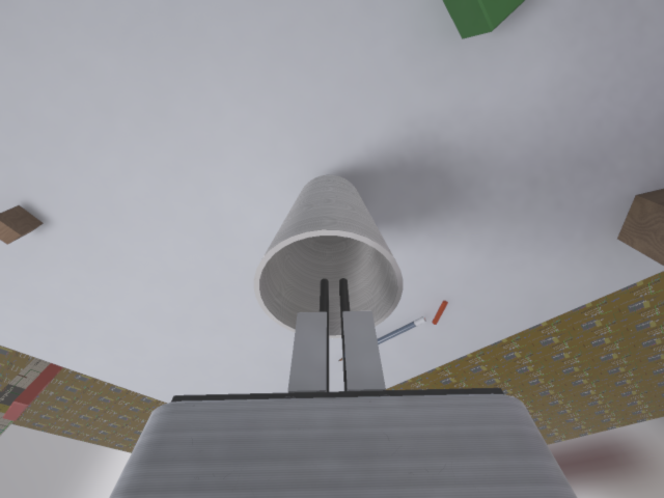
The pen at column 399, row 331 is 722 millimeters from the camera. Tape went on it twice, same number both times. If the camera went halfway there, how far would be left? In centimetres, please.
36.1cm

